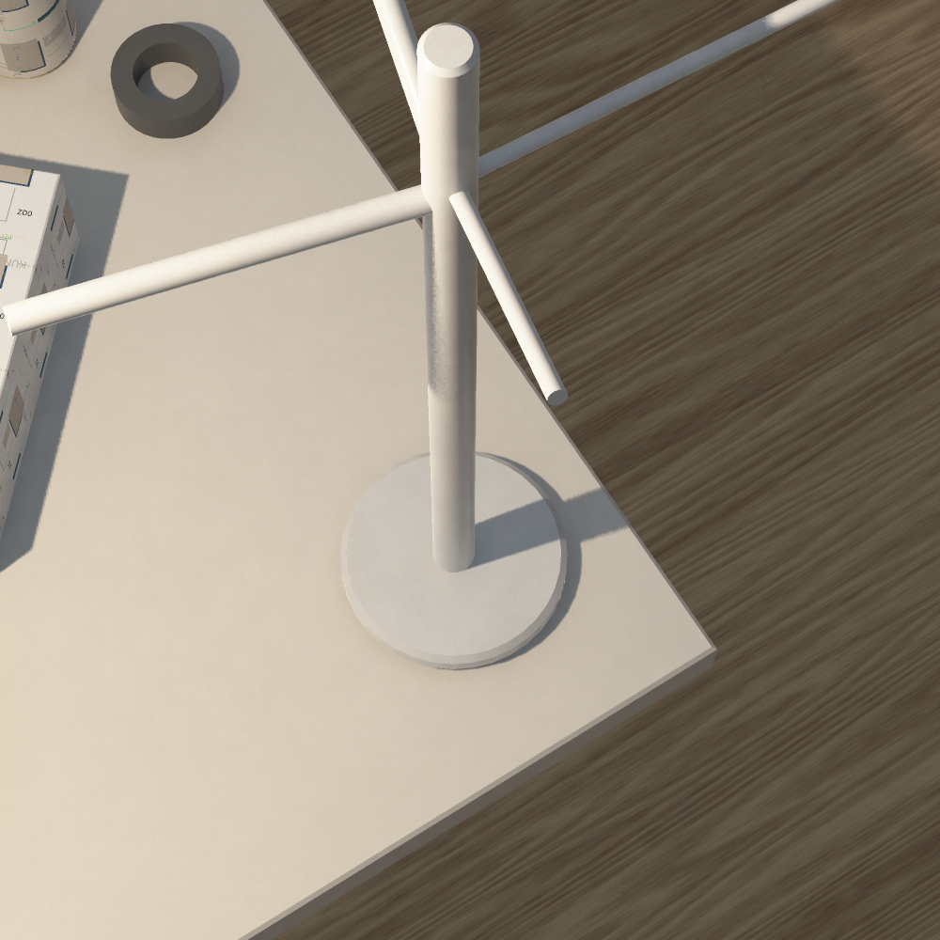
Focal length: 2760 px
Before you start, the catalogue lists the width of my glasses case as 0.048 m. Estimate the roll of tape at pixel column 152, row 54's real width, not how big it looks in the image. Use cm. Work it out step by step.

Distance ≈ 134.2 cm
Endpoints: (113, 90), (220, 72)
Apparent size = sqrt((220 - 113)^2 + (90 - 72)^2) = 109 px
Real size = distance * apparent size / focal length = 134.2 * 109 / 2760 = 5.3 cm
